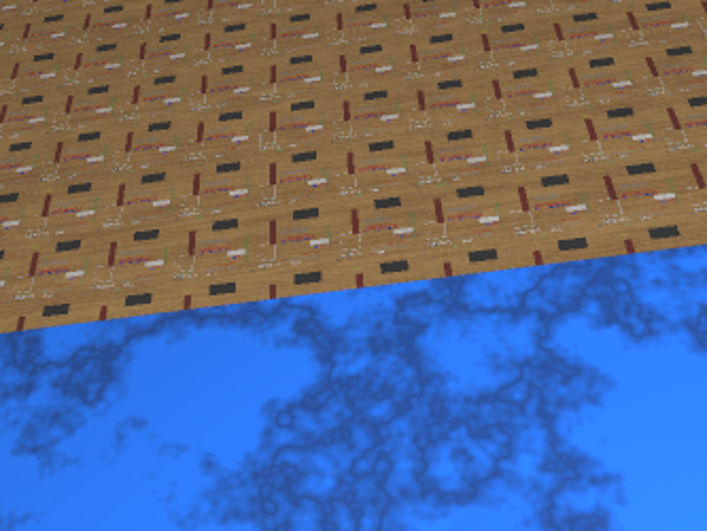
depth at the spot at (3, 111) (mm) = 1995
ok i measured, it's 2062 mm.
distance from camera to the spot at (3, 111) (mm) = 2062
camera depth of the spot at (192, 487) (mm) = 481
